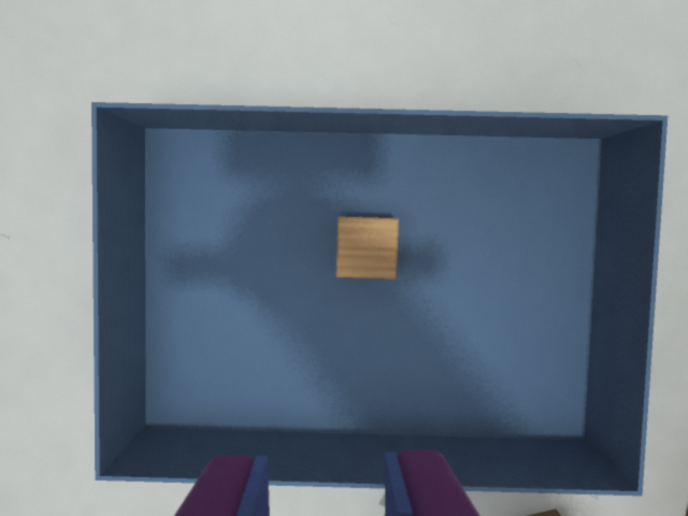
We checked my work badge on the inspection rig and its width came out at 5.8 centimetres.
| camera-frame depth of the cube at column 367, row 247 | 25.9 centimetres |
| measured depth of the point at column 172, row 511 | 30.3 centimetres |
